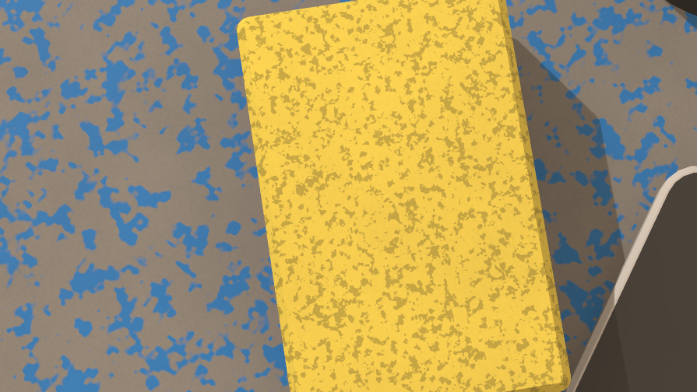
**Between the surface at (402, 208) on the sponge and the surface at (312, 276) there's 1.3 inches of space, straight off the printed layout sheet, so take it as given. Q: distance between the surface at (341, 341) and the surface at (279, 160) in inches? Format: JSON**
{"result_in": 2.2}

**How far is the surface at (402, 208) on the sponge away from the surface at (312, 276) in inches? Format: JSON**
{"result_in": 1.3}

